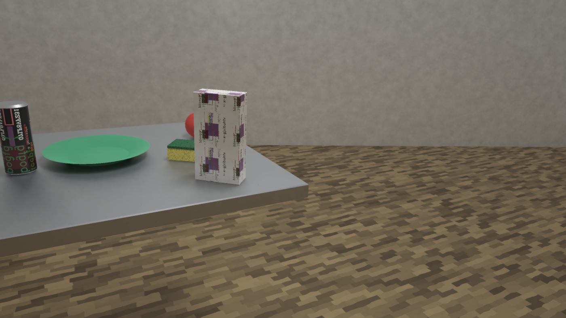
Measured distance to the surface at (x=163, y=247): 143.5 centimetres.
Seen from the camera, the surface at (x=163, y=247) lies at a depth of 143.5 centimetres.
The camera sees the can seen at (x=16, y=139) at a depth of 56.7 centimetres.
